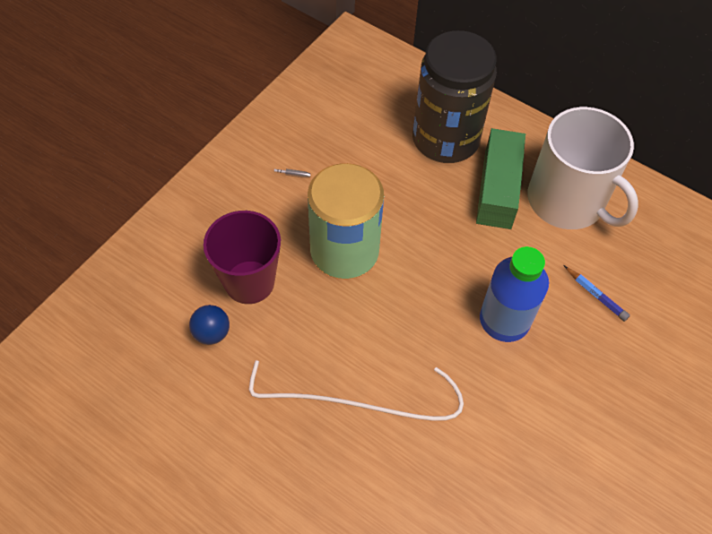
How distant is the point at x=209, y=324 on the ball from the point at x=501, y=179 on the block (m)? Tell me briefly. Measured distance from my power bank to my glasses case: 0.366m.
Just about 0.347m.

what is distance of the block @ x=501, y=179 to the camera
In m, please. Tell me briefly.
Approximately 0.874m.

